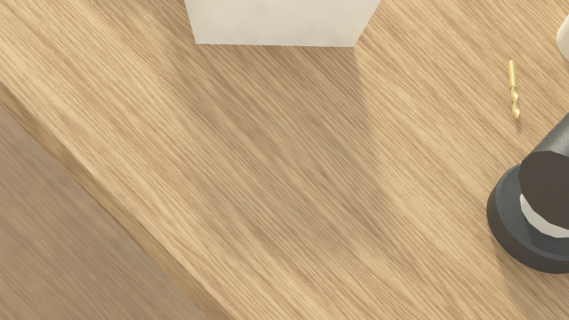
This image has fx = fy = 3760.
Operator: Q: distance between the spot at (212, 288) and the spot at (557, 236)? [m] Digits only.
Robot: 0.43
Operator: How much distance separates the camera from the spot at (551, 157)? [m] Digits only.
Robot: 4.18
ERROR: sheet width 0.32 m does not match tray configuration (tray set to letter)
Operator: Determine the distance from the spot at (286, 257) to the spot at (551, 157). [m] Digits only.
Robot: 0.32
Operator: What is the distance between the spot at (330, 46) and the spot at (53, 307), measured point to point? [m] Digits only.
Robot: 0.77
